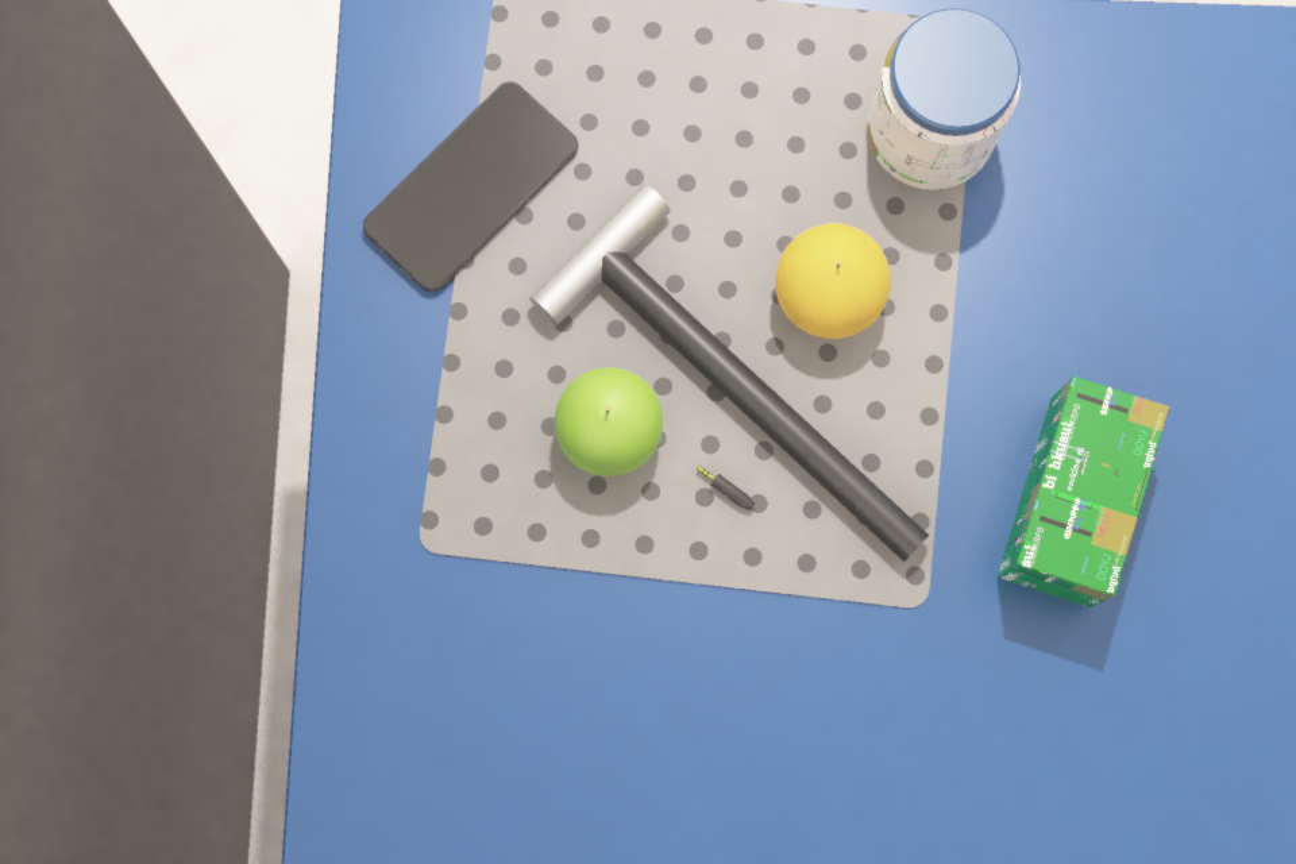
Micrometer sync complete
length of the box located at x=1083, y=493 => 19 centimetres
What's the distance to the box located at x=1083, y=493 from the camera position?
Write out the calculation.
Physical size = 19.0 cm (from the question)
Endpoints: (1053, 595), (1115, 389)
Apparent size = sqrt((1115 - 1053)**2 + (595 - 389)**2) = 215 px
Focal length ~ 1950 px
Distance from the camera = focal length * physical size / apparent size = 1950 * 19.0 / 215 = 172.3 cm
